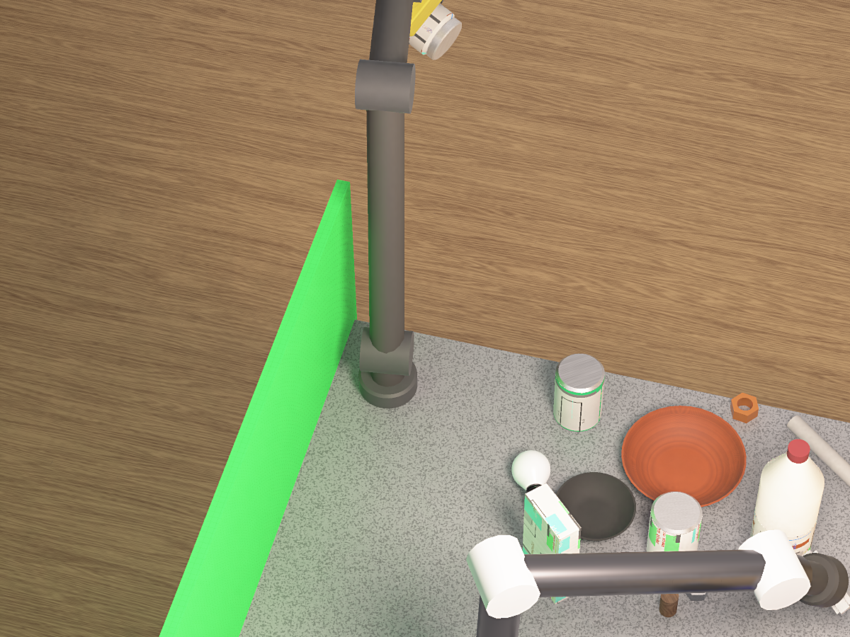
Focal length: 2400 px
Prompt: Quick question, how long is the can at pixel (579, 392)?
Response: 0.12 m

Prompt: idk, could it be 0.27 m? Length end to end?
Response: 0.12 m

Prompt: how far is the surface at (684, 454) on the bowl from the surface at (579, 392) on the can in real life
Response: 0.2 m

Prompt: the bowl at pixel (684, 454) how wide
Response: 0.19 m

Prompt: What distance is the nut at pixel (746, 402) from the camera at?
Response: 3.7 m

